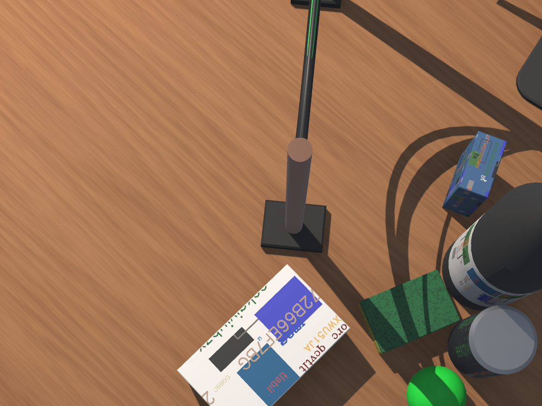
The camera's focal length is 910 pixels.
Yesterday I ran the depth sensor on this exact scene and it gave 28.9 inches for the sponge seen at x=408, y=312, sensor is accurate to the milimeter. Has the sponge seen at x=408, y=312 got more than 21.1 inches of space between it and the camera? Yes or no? Yes
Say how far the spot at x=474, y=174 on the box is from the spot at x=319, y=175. 5.5 inches
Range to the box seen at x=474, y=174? 27.8 inches
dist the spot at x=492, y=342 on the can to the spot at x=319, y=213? 7.2 inches
